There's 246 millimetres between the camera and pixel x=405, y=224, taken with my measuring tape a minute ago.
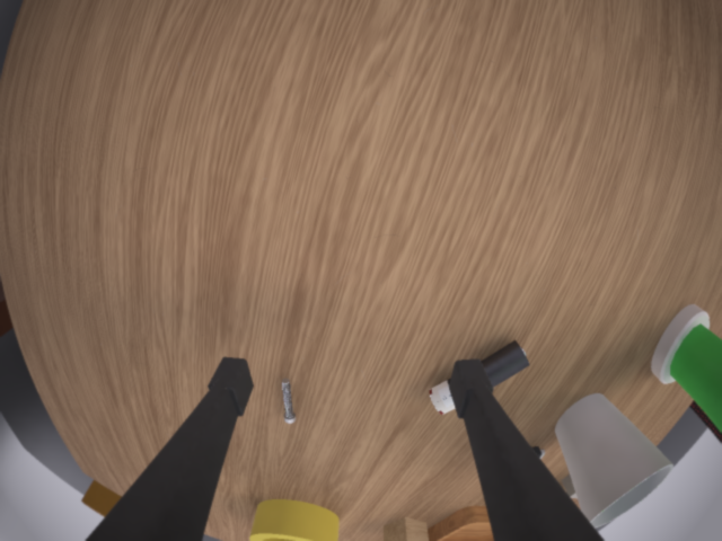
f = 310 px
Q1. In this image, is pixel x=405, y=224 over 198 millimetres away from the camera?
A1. yes

